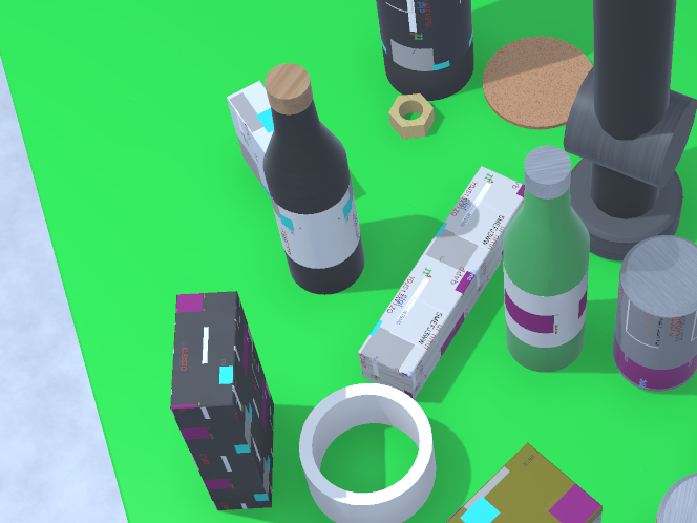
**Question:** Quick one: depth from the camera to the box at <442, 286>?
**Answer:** 117.3 cm

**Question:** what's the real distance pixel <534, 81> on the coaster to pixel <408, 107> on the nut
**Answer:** 10.9 cm

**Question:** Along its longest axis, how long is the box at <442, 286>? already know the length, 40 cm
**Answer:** 40 cm

